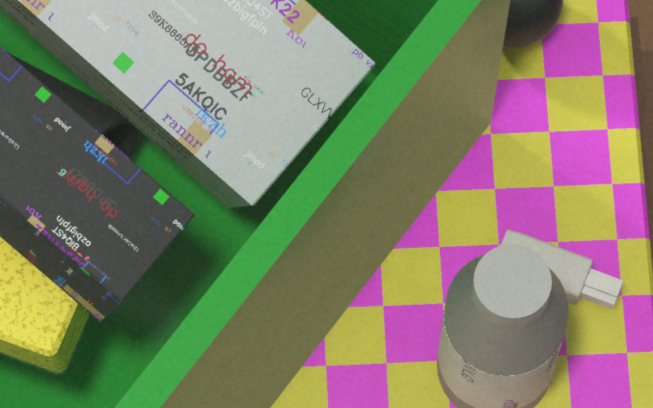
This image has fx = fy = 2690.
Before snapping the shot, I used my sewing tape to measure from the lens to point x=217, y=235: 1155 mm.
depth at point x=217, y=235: 1155 mm
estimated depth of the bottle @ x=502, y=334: 1045 mm
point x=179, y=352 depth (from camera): 962 mm
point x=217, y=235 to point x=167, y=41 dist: 139 mm
